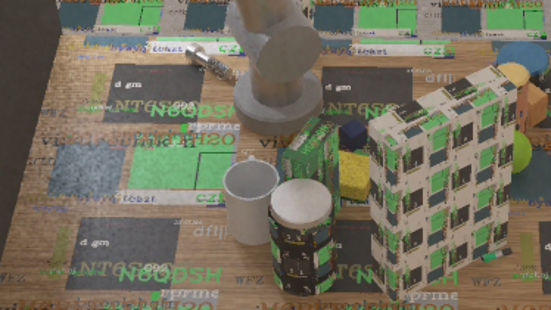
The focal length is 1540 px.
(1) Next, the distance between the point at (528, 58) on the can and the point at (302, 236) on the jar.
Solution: 0.57m
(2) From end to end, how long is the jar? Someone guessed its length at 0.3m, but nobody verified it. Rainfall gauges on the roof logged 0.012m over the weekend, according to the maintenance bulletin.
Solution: 0.17m
